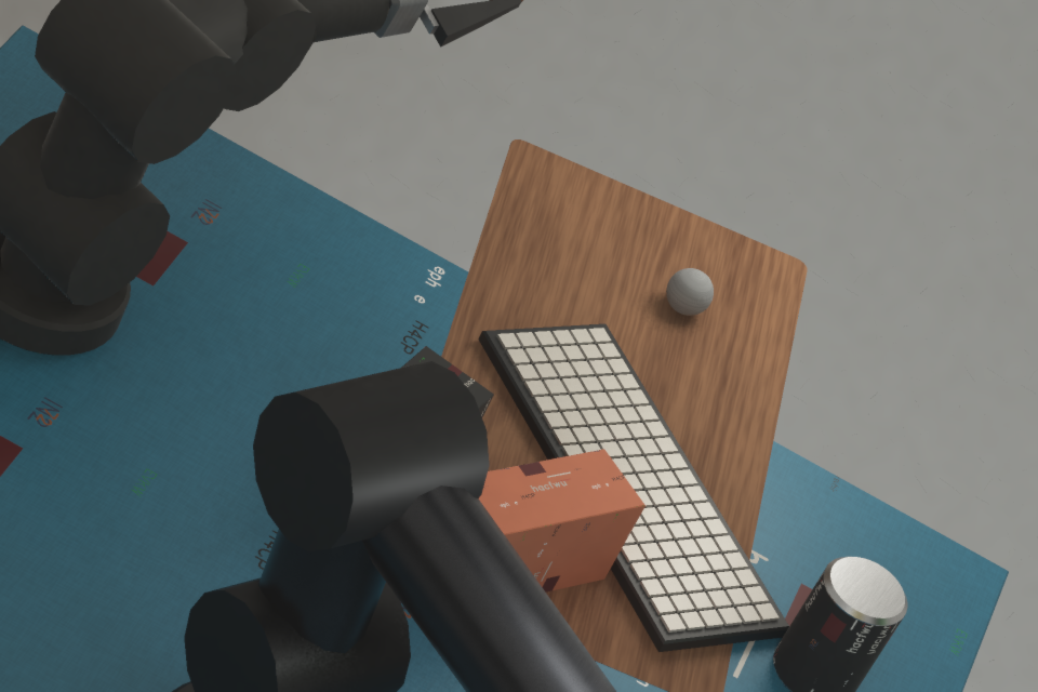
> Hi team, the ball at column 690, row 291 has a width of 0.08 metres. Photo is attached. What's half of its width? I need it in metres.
0.04 metres
